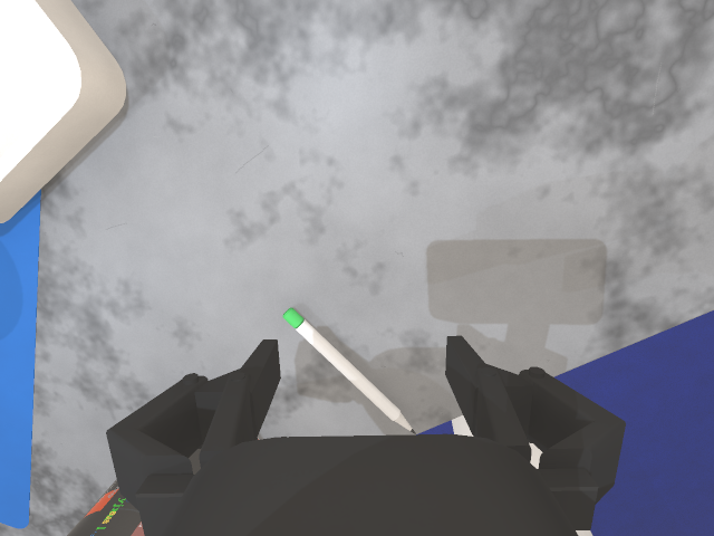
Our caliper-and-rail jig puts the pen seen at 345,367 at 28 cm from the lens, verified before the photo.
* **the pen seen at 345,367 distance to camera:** 28 cm
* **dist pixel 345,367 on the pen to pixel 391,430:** 8 cm
